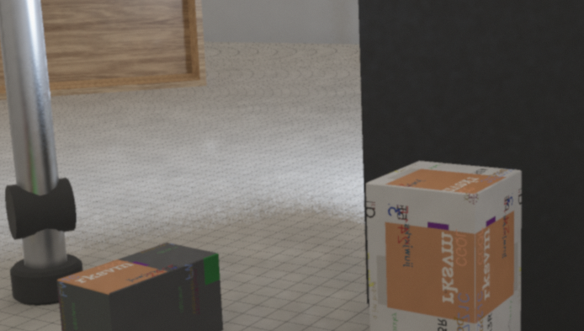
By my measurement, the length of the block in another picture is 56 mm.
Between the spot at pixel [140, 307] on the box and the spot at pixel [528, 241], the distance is 326 mm.
